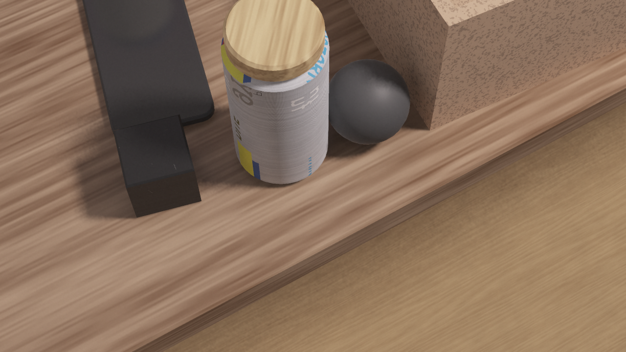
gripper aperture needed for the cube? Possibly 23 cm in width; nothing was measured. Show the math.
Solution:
Distance from the camera ≈ 64.2 cm
Edges: (123, 174), (191, 157)
Size in pixels = √((191 − 123)² + (174 − 157)²) = 70 px
Focal length ≈ 1000 px
Actual size = distance from the camera × size in pixels ÷ focal length = 64.2 × 70 ÷ 1000 = 4.5 cm
